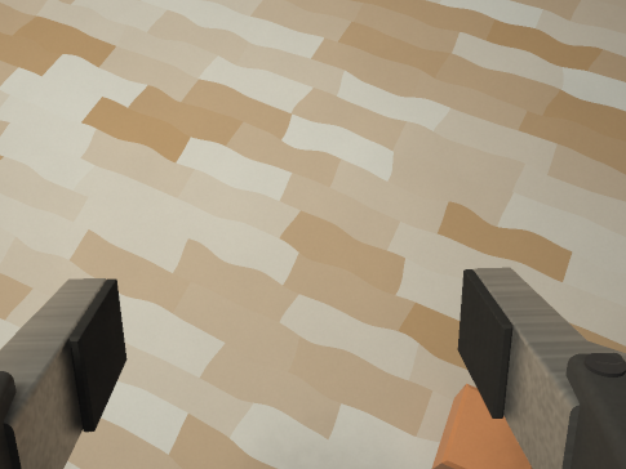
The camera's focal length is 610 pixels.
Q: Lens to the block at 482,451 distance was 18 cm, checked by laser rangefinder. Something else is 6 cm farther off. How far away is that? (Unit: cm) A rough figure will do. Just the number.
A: 24
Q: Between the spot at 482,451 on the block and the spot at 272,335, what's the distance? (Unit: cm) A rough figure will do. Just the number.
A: 8
